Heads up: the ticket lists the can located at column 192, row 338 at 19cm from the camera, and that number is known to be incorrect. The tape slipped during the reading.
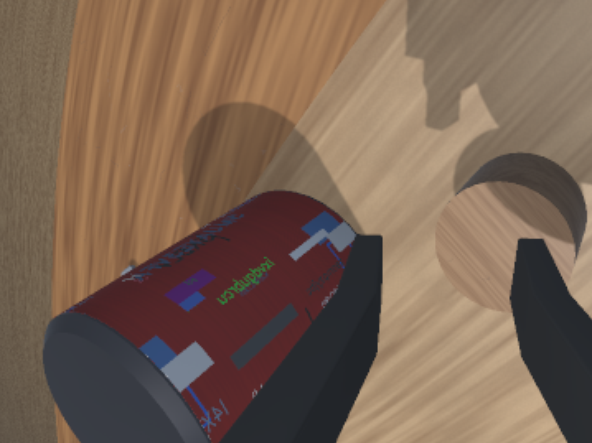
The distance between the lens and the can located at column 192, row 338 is 16cm.
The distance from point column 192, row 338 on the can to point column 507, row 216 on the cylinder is 9cm.
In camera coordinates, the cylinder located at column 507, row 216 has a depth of 17cm.
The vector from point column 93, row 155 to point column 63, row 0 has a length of 127cm.
